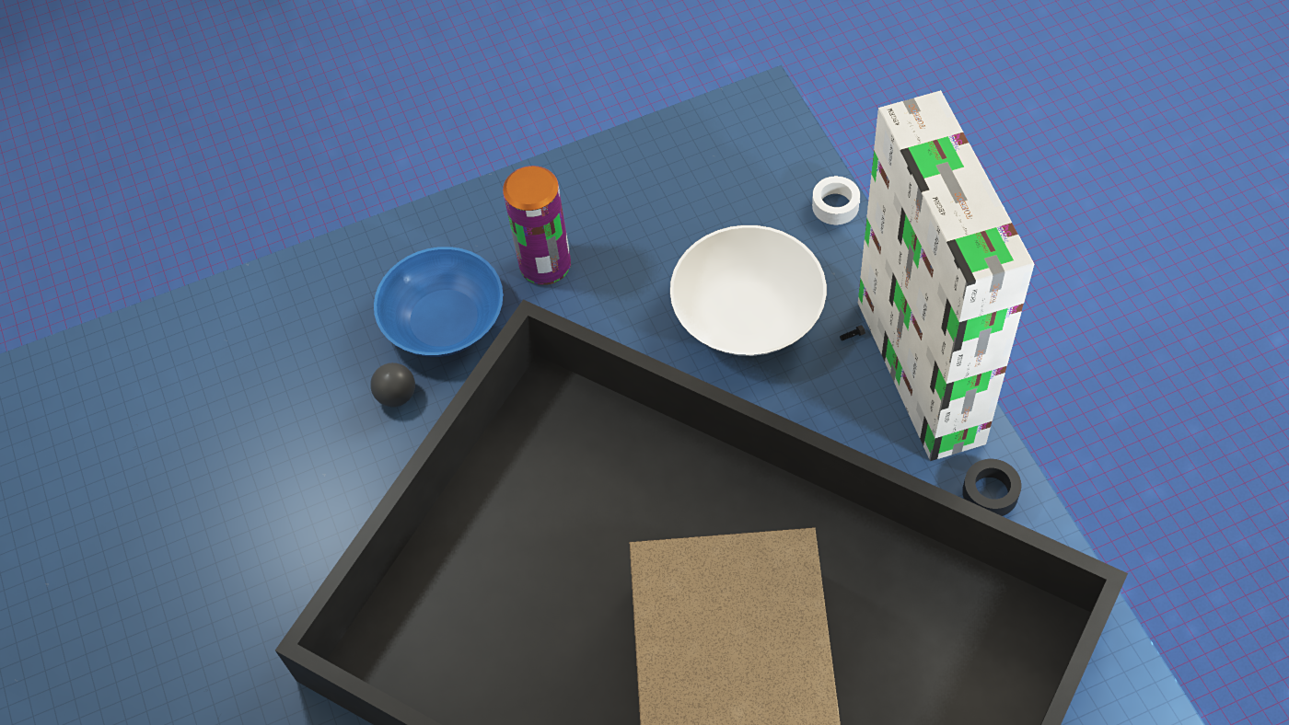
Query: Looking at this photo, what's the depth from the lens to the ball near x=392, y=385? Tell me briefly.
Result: 1.52 m from the camera.
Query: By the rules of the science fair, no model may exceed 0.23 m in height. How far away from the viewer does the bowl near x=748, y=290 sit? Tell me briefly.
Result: Looks like 1.59 m.
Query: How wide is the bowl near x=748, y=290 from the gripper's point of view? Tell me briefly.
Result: Probably around 0.15 m.
